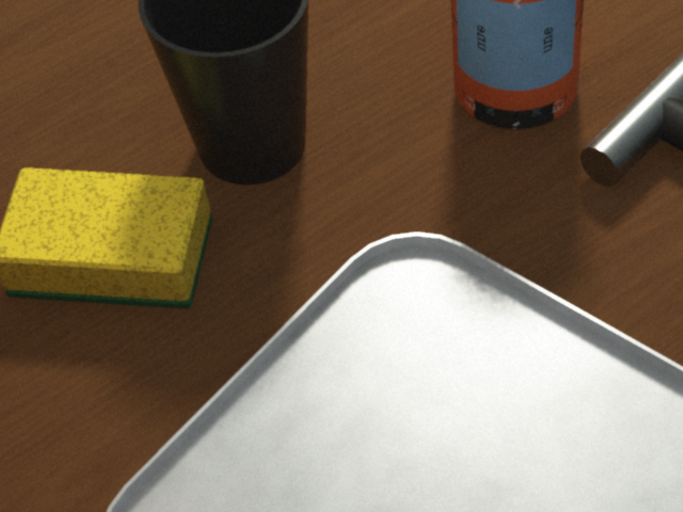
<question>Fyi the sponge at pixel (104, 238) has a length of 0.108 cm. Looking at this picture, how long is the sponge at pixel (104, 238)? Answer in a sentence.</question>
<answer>It looks closer to 0.108m, so I'd double-check that 0.108 cm.</answer>
